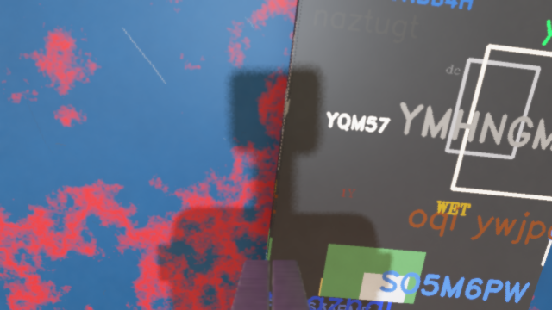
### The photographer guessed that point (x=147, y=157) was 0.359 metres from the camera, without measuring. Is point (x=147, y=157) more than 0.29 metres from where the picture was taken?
no

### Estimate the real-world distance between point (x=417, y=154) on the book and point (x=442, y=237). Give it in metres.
0.042 metres

